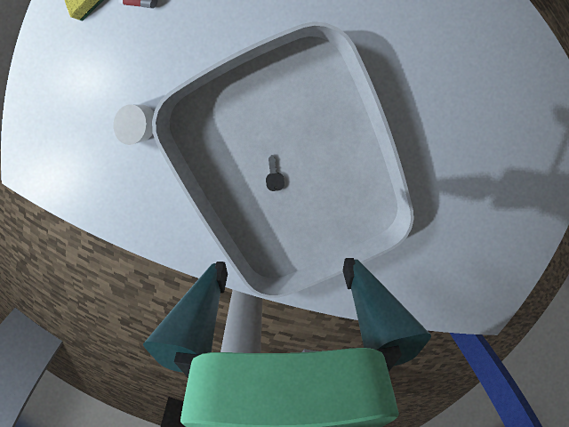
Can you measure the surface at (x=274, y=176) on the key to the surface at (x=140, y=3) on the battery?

26 cm

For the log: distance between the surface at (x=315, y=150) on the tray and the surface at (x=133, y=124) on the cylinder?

19.6 cm

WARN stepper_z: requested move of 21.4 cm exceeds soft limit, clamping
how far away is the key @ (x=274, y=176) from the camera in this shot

26.2 cm

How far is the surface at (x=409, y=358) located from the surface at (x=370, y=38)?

28.8 cm

